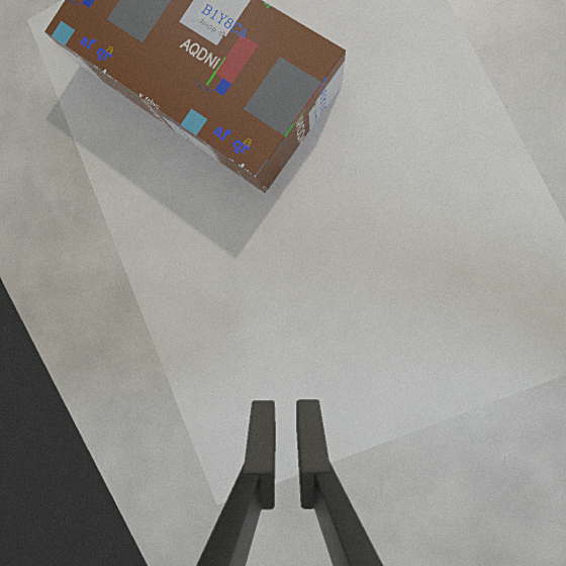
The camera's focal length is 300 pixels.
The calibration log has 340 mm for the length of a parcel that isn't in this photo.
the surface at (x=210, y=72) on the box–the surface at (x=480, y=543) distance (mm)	406
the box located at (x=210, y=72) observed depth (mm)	225
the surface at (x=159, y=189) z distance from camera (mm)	267
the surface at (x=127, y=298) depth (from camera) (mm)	267
